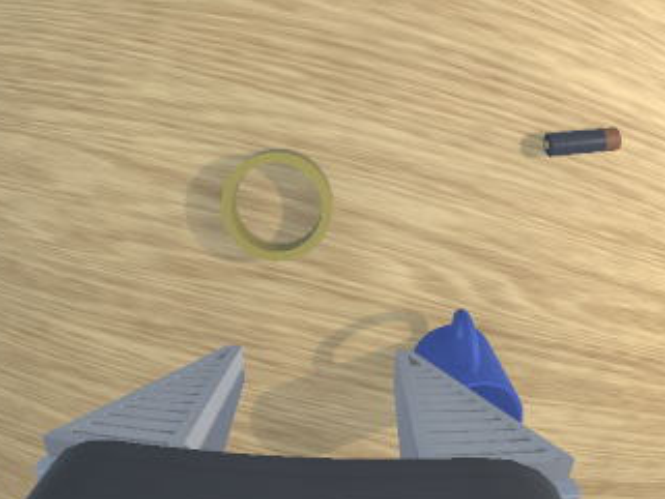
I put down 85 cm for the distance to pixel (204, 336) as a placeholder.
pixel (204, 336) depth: 50 cm
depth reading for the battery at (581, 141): 42 cm
